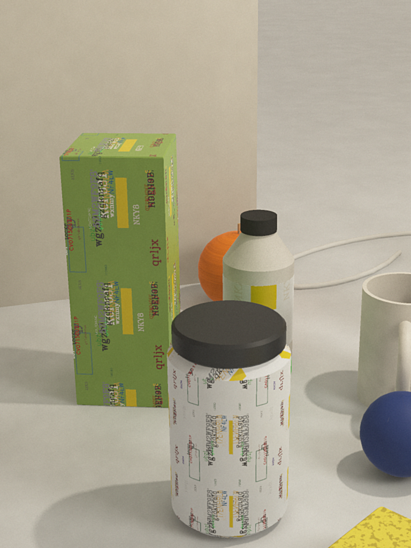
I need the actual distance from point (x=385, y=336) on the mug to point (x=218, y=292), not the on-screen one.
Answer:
approx. 218 millimeters
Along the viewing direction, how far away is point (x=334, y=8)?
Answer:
approx. 3523 millimeters
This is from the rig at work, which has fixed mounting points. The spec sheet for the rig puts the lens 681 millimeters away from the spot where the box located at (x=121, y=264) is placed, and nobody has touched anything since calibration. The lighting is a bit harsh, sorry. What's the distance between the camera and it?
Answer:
681 millimeters
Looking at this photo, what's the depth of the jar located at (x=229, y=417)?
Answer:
approx. 534 millimeters
